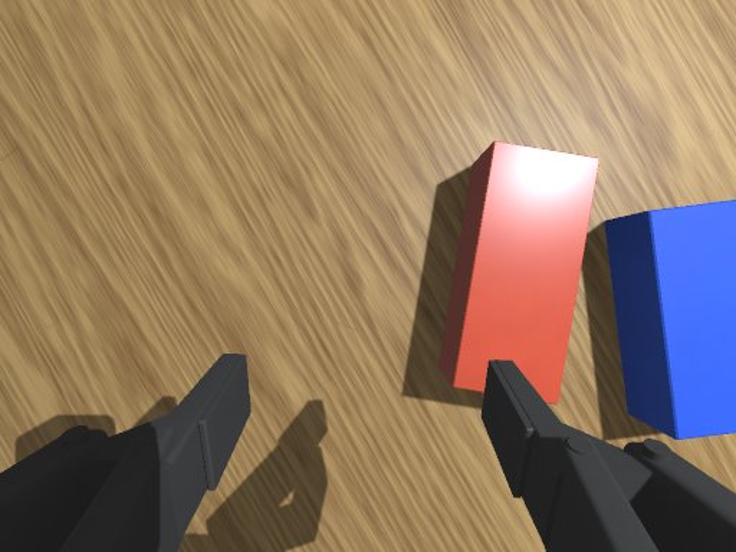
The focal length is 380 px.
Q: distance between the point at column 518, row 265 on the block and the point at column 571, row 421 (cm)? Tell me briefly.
About 11.5 centimetres, straight-line.
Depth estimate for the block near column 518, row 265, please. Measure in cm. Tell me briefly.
Approximately 19.1 centimetres.
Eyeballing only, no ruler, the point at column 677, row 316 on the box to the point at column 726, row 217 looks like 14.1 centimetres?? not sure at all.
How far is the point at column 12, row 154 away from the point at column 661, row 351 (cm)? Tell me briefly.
38.7 centimetres or so.
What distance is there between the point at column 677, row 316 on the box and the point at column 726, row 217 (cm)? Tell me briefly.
About 5.6 centimetres apart.
